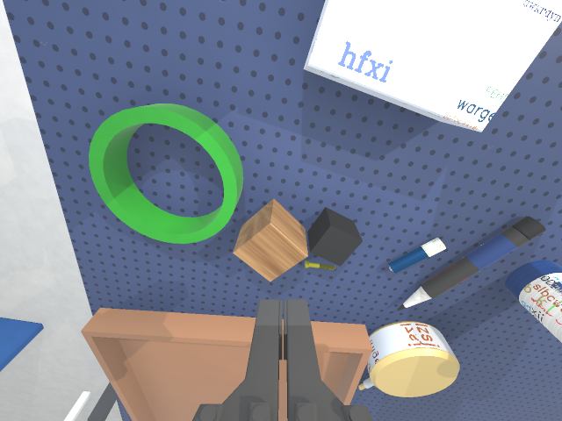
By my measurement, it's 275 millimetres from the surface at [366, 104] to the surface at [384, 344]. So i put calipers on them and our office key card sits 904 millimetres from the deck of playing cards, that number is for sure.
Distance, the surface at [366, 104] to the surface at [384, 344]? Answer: 275 millimetres
